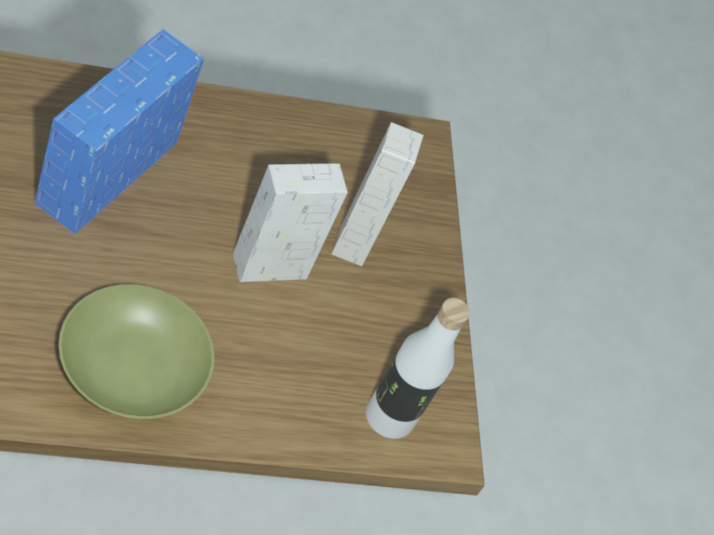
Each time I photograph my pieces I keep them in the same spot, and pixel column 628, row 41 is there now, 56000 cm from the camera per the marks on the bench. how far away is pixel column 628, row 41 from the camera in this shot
56000 cm can't be right. It looks like about 350 cm.
